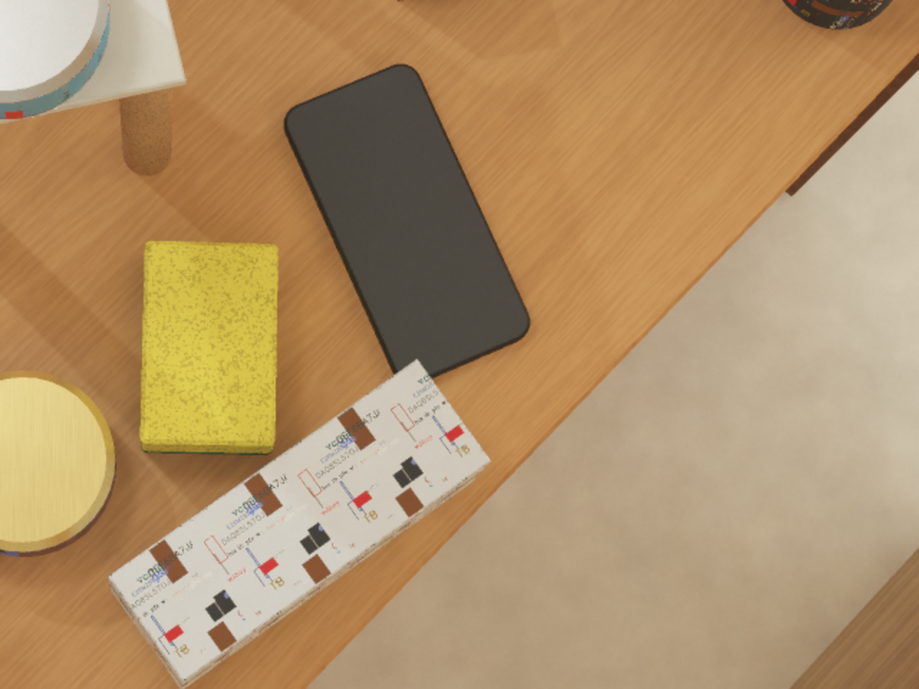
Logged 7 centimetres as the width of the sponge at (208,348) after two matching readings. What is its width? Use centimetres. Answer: 7 centimetres
